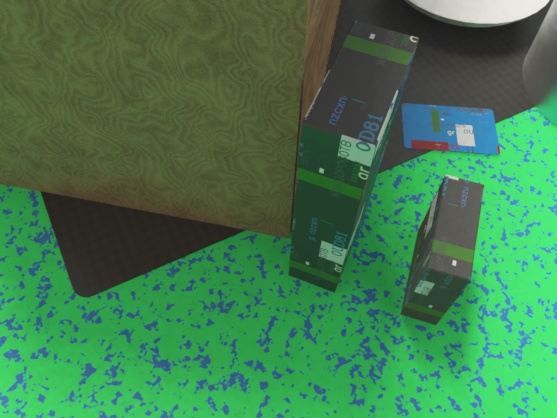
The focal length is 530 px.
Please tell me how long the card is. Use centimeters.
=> 8.6 centimetres
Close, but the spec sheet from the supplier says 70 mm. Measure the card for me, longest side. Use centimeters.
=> 7 centimetres
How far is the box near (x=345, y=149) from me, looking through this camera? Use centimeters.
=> 21.4 centimetres
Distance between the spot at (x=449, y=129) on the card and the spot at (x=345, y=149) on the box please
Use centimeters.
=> 21.3 centimetres
